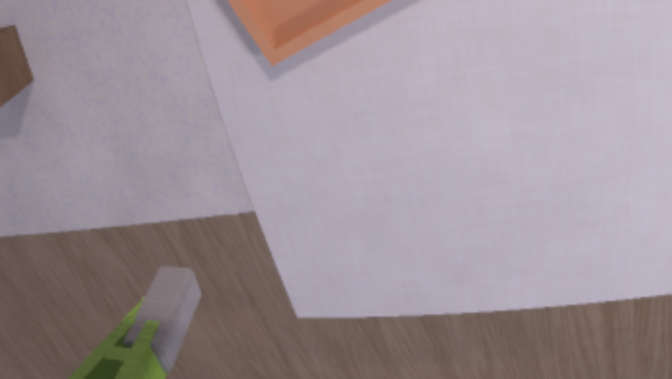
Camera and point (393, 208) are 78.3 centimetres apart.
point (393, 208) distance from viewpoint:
78.3 centimetres
